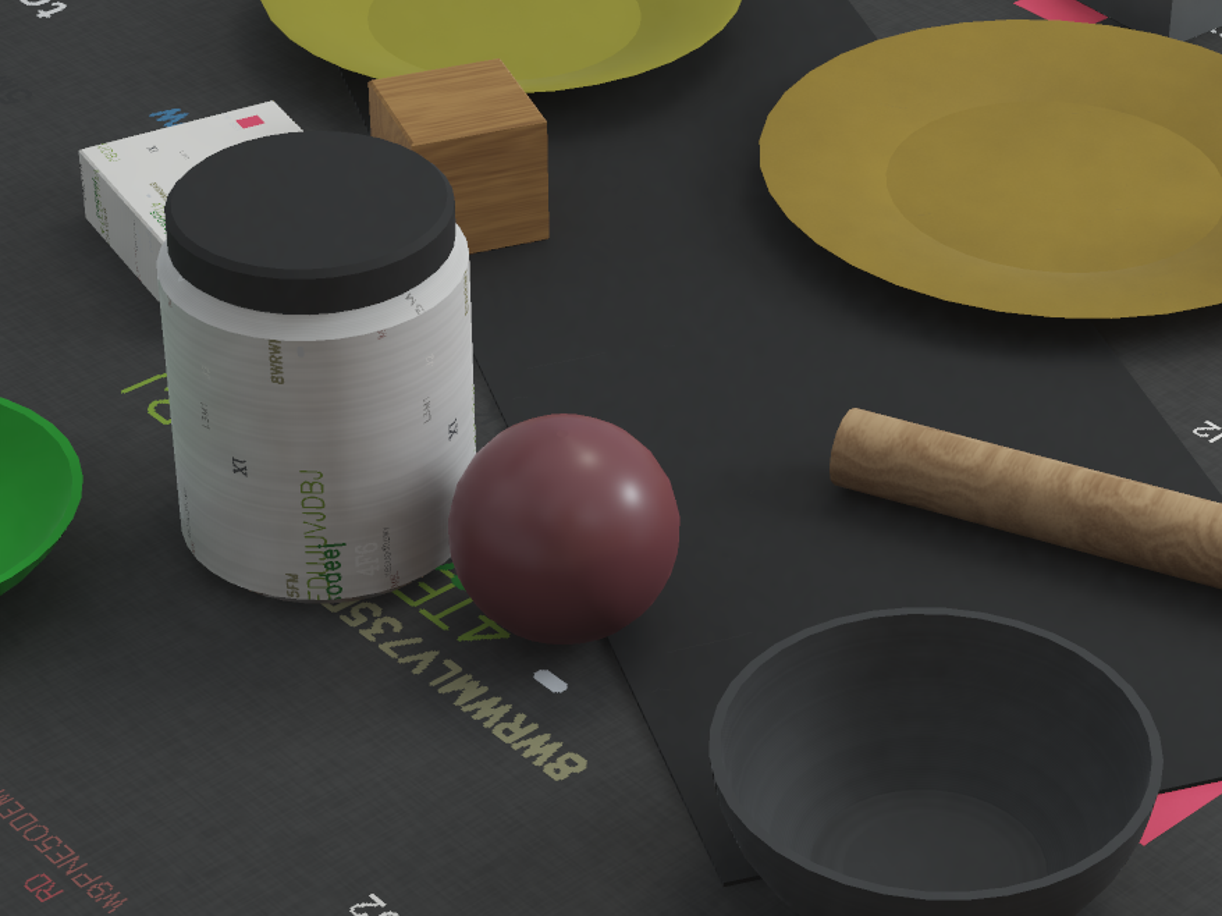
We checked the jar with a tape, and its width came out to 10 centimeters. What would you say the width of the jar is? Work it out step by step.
Physical span ~ 10.0 cm (from the question)
So the width is 10.0 cm.
